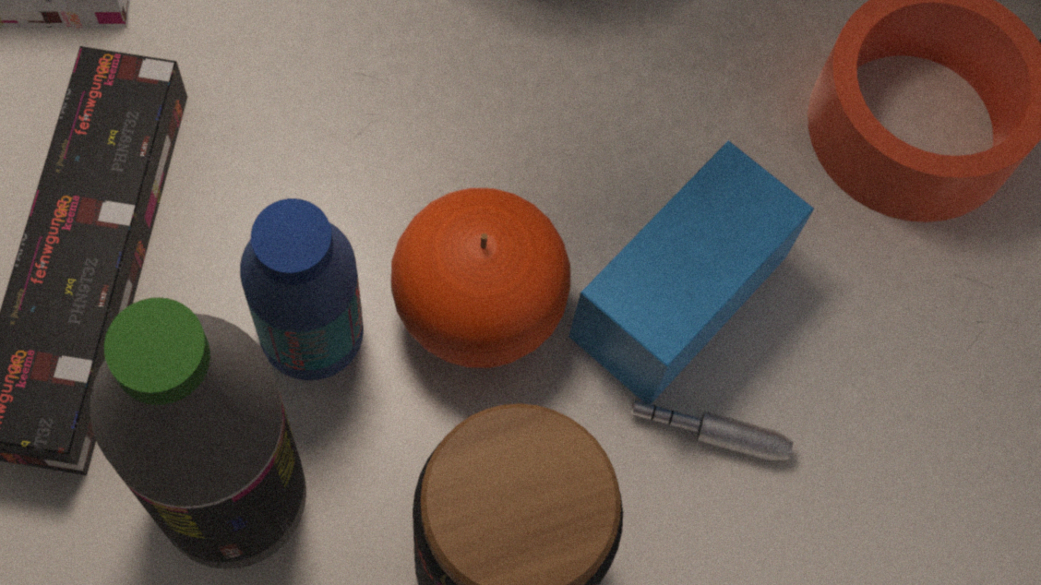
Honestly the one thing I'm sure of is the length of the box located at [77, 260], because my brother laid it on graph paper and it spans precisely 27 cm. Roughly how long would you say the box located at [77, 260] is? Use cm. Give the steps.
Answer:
Actual size = 27.0 cm, as given
So the length is 27.0 cm.
